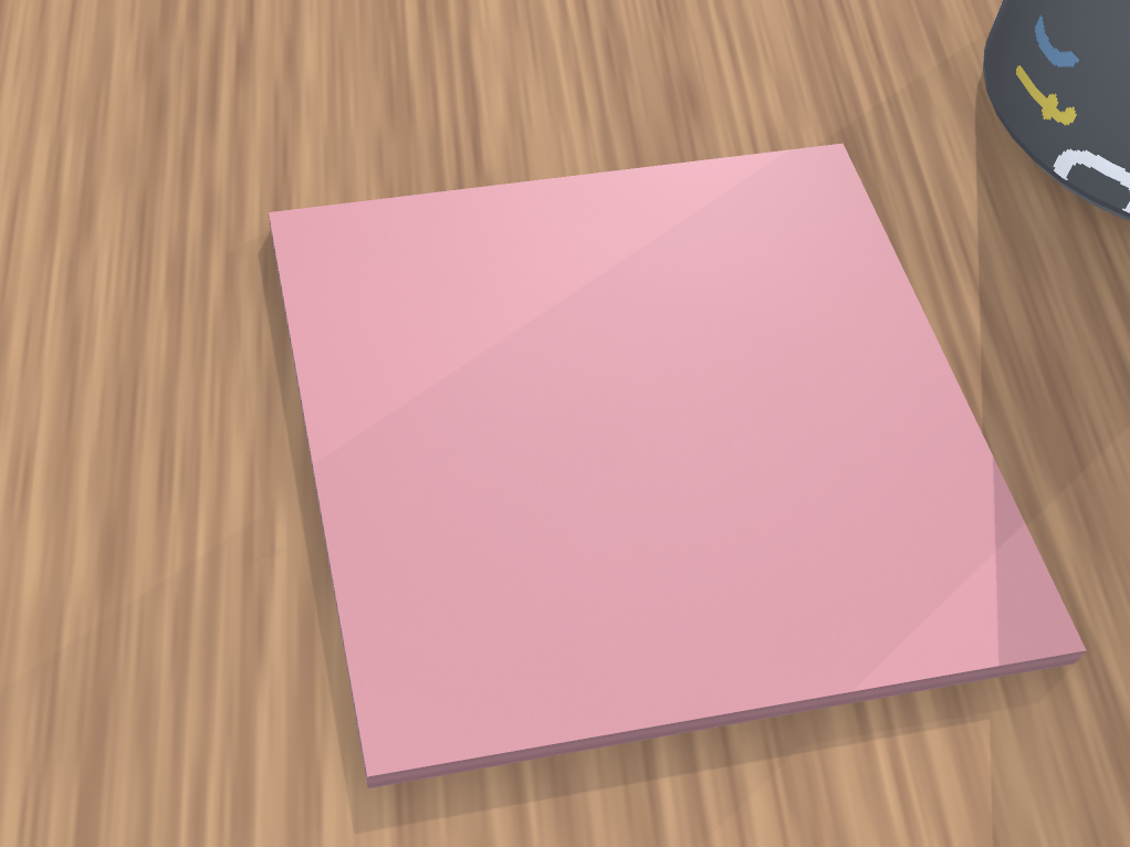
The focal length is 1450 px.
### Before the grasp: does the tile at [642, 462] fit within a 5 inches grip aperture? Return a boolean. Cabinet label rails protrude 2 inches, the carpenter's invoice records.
True.

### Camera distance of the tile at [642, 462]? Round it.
8 inches.

